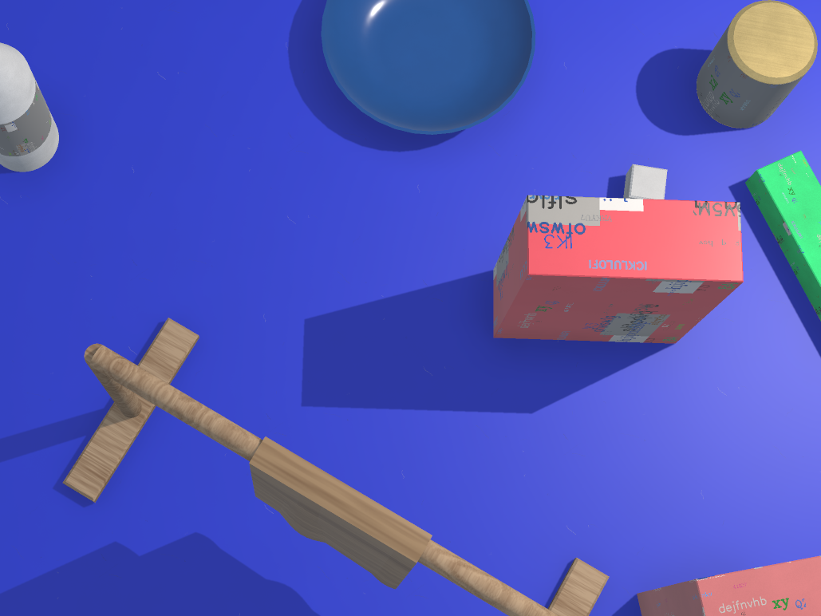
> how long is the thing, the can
12.2cm
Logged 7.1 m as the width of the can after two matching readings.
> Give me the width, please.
I think there's been a mix-up: it looks like 7.1cm, not 7.1 m.
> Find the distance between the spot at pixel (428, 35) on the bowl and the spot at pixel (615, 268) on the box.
35.5cm
